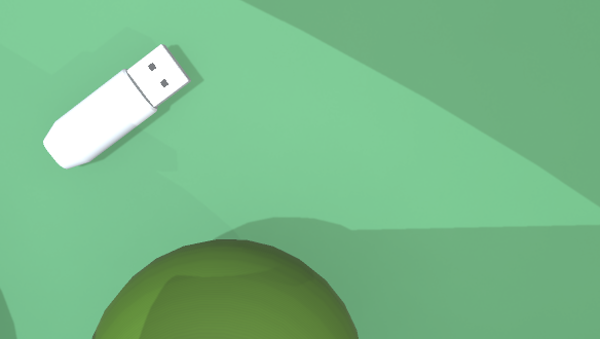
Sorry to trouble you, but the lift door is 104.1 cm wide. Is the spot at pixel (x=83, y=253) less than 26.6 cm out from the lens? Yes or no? Yes
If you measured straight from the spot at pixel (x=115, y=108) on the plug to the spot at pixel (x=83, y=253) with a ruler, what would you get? 4.6 cm
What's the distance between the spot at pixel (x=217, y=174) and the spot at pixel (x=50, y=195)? 4.9 cm
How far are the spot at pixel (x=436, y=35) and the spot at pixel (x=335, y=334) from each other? 8.6 cm
